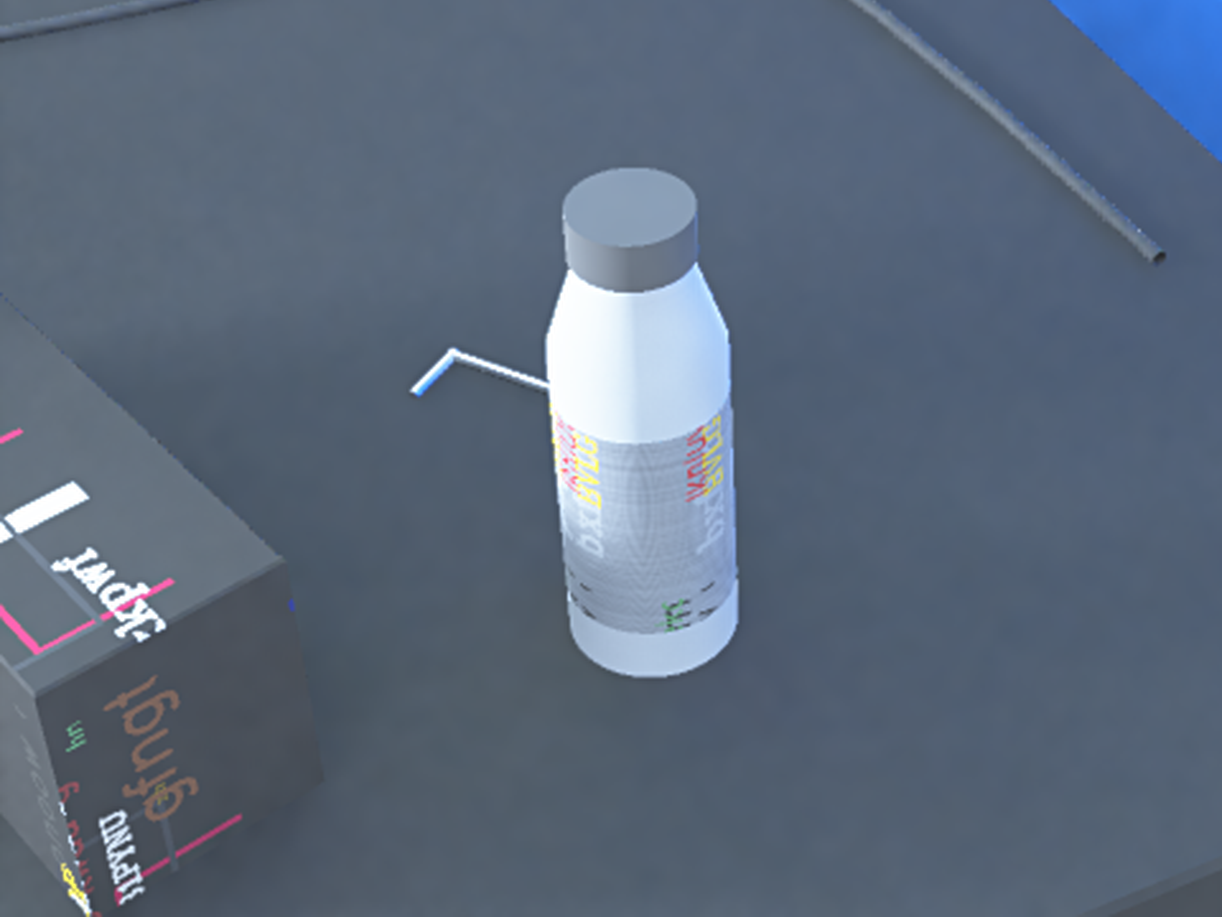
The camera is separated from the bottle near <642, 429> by 62 centimetres.
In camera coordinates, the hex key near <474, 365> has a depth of 76 centimetres.
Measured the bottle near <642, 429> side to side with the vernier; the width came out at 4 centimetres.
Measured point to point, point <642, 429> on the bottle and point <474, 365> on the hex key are 15 centimetres apart.
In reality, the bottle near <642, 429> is 4 centimetres wide.
